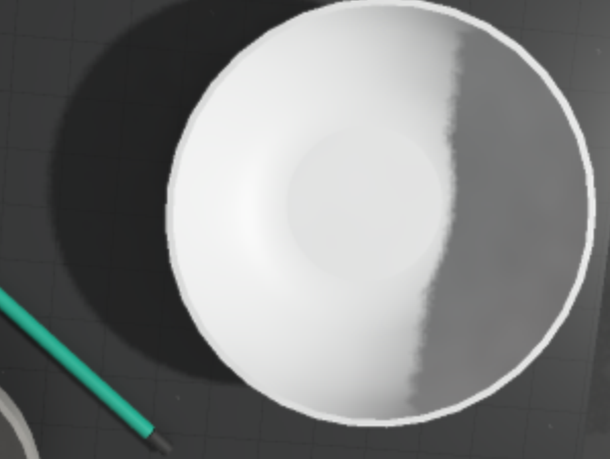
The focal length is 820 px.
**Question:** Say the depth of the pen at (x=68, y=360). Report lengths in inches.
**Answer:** Approximately 15 inches.

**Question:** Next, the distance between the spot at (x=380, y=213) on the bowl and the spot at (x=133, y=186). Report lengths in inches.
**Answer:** Around 4.6 inches, point to point.

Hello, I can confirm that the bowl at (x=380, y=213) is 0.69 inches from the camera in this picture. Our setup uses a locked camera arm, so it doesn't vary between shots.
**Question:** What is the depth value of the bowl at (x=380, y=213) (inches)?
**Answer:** It looks closer to 15.4 inches, so I'd double-check that 0.69 inches.

